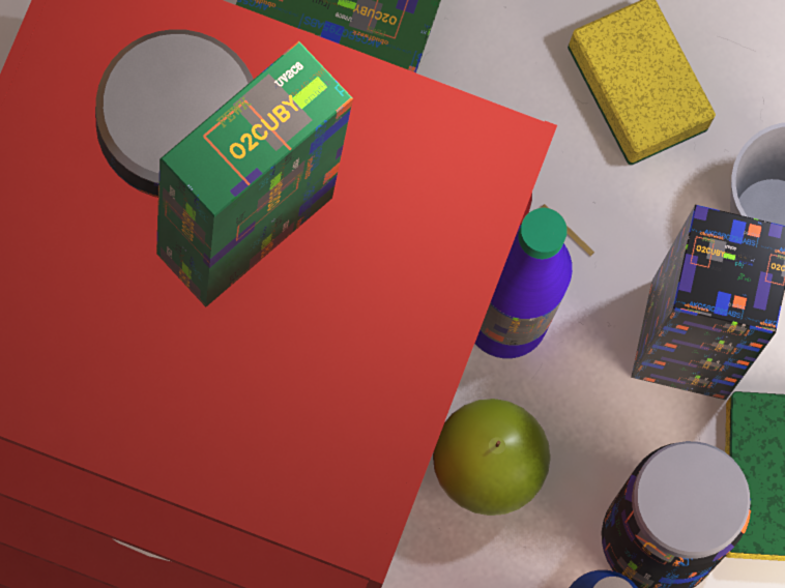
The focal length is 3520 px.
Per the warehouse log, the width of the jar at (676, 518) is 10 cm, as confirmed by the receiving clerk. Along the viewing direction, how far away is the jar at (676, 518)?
283 cm
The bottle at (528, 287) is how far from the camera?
285 cm
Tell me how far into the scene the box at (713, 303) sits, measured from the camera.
281 cm
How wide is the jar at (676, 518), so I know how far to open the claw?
10 cm
